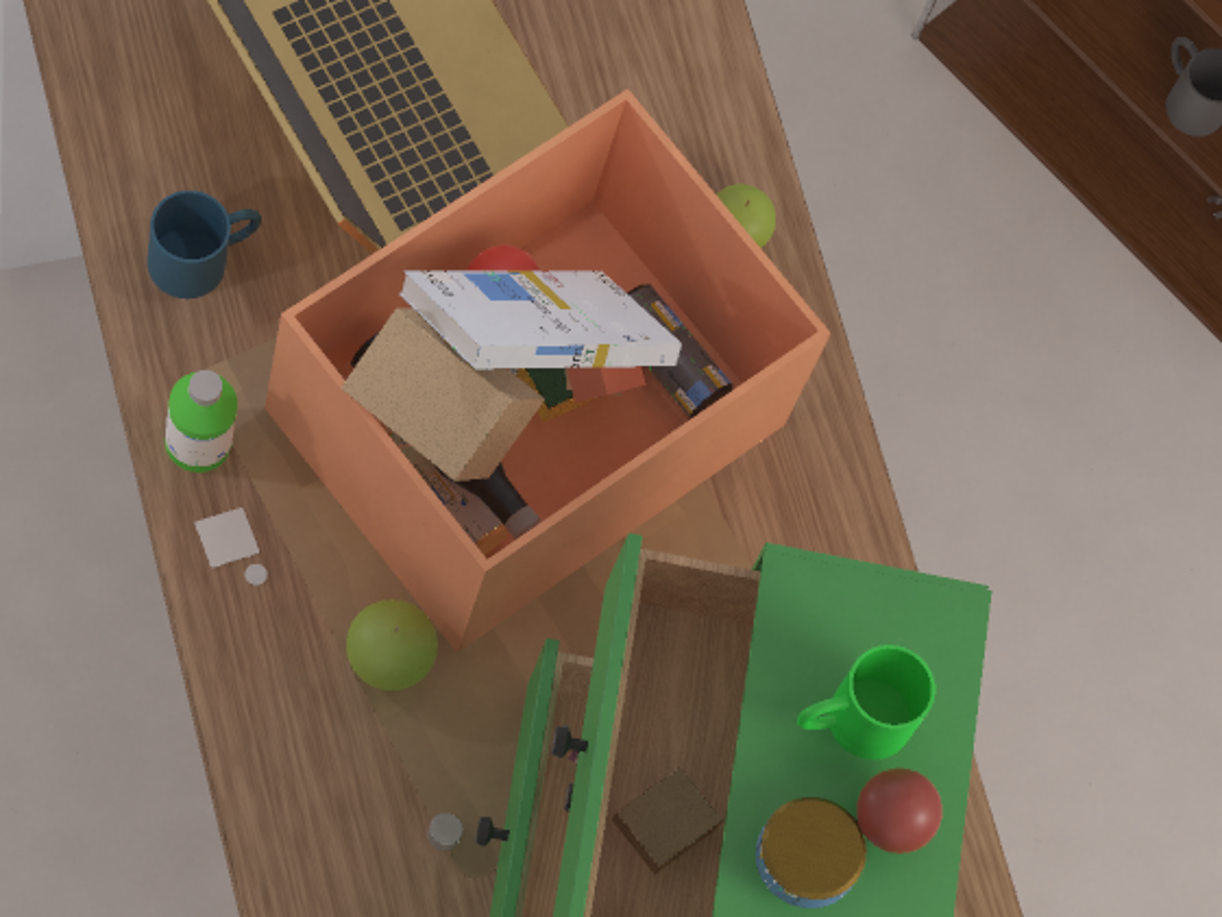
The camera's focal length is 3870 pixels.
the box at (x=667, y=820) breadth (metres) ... 0.07
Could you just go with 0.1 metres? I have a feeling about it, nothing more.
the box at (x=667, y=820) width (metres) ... 0.07
